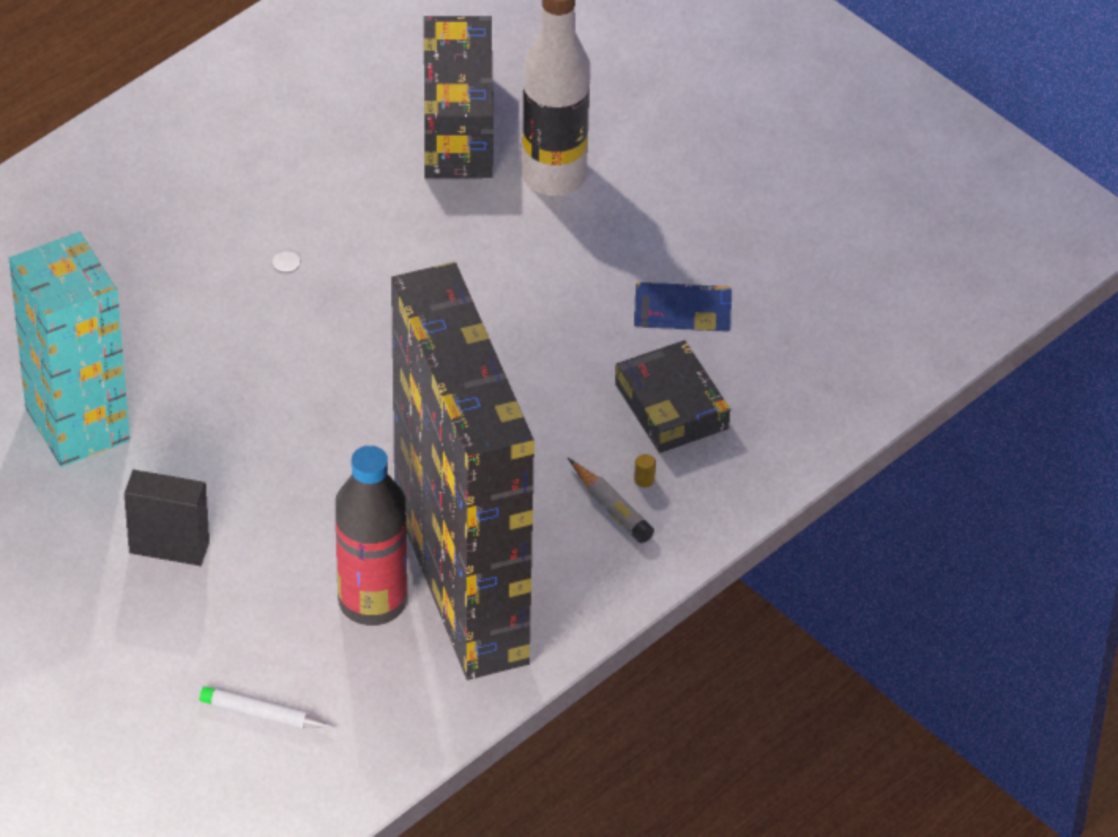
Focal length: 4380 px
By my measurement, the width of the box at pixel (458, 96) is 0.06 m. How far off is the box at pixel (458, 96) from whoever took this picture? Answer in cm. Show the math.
Physical span = 6.0 cm (your figure)
Edge pixels: (424, 96), (492, 96)
Span in the image = 492 − 424 = 68 px
Distance from the camera = focal length × physical span ÷ span in the image = 4380 × 6.0 ÷ 68 = 386.5 cm
